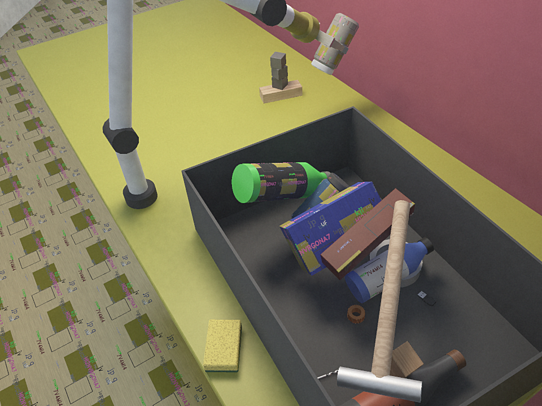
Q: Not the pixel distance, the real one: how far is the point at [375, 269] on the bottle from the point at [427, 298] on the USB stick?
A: about 122mm
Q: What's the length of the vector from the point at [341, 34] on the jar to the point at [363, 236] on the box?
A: about 551mm
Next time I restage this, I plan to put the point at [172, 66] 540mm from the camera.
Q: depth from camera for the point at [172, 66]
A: about 1552mm
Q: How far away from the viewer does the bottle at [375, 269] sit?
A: about 860mm
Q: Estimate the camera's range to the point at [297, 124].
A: about 1303mm
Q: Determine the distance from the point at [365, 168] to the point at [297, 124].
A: about 278mm
